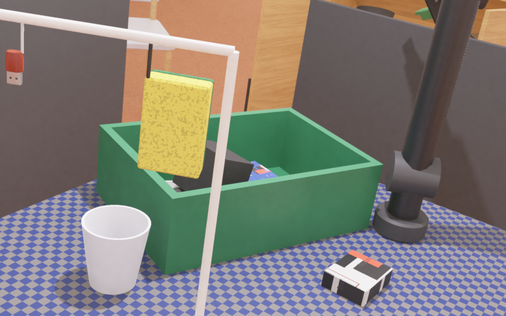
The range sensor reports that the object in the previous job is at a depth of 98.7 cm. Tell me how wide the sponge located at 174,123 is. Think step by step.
Distance ≈ 59.1 cm
Endpoints: (141, 119), (208, 128)
Size in the image = √((208 - 141)² + (128 - 119)²) = 68 px
Focal length ≈ 680 px
True size = distance × size in the image / focal length = 59.1 × 68 / 680 = 5.9 cm
